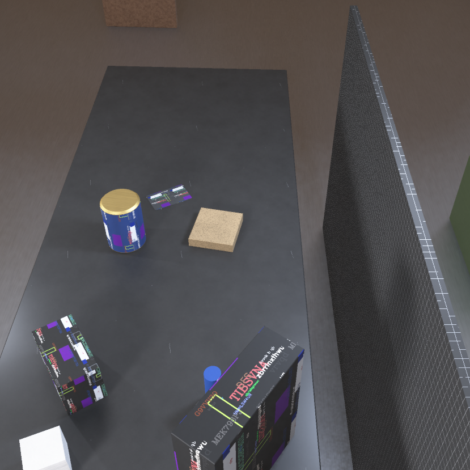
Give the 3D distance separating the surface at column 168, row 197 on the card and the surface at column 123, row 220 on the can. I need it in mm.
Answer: About 200 mm, straight-line.
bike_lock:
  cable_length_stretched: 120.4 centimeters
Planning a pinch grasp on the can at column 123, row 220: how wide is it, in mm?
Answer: Around 72 mm, I'd say.
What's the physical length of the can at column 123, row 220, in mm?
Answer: Looks like 126 mm.
